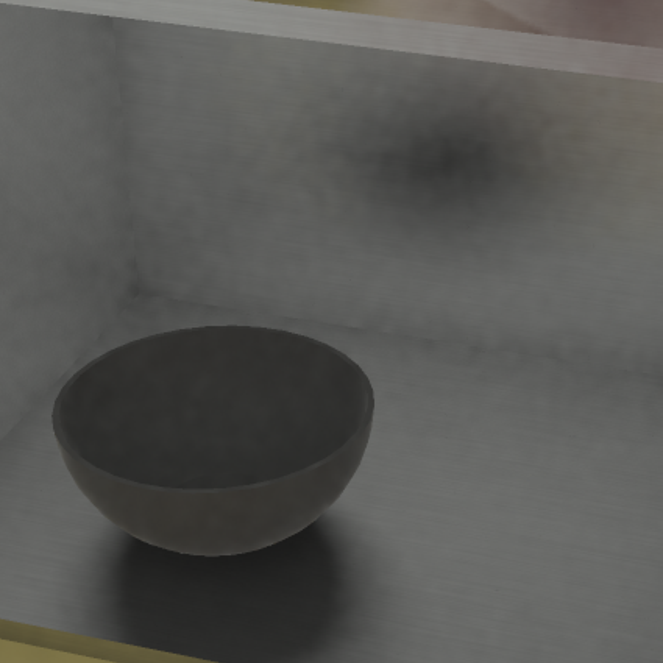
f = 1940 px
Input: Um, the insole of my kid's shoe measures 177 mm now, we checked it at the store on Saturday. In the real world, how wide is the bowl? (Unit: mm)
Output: Approximately 139 mm.
